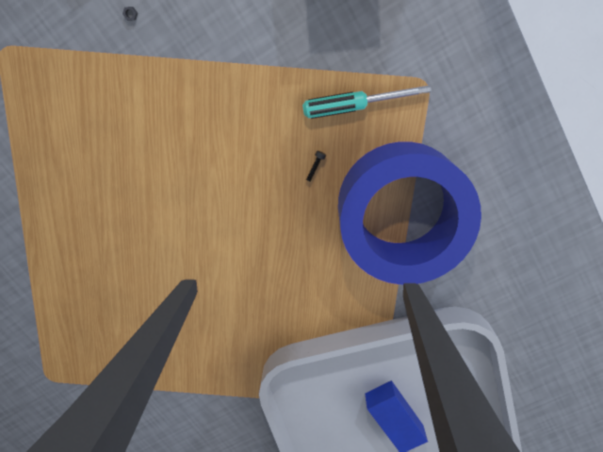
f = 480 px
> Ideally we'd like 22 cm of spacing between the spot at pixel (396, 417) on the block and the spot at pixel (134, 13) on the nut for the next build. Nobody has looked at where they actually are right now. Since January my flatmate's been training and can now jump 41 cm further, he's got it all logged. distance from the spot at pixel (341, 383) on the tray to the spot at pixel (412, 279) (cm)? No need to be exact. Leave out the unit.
16
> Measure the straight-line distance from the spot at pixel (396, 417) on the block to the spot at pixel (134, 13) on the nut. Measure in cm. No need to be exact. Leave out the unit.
44
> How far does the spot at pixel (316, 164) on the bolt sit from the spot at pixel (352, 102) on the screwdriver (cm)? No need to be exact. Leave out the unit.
6
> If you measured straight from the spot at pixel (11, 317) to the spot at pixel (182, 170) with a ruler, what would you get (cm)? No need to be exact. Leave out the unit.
24
